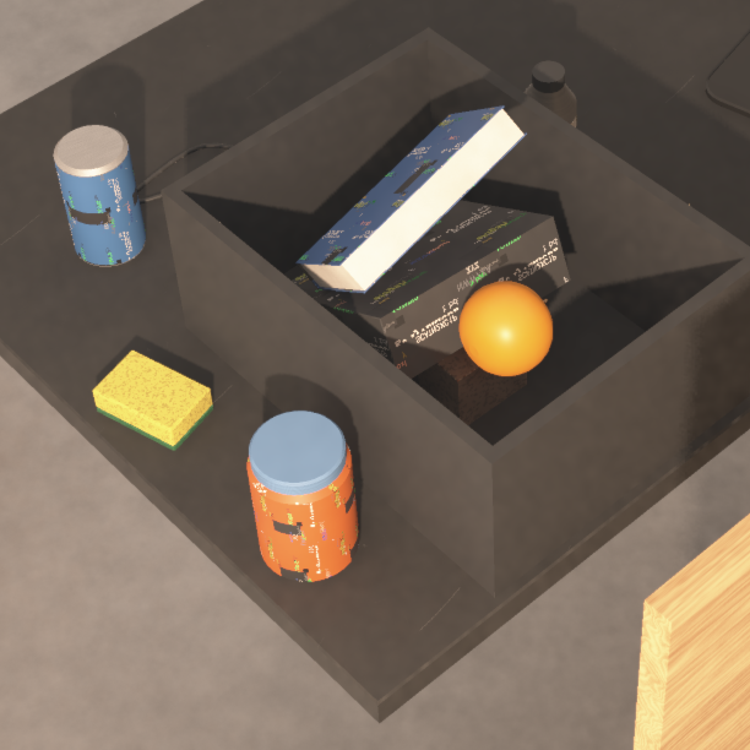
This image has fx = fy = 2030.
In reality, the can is 0.06 m wide.
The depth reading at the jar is 1.54 m.
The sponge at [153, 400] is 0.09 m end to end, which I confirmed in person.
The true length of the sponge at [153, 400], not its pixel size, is 0.09 m.
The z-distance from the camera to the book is 1.54 m.
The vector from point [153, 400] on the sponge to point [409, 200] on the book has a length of 0.29 m.
